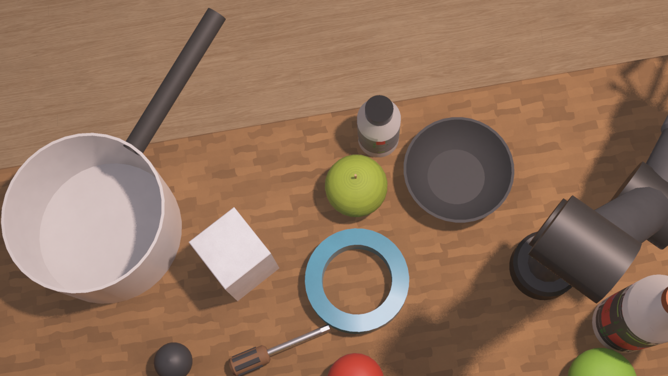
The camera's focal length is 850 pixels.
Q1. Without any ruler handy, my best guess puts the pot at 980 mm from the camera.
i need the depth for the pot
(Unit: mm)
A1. 973 mm

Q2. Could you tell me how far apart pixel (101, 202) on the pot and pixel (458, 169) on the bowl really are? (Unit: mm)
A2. 409 mm

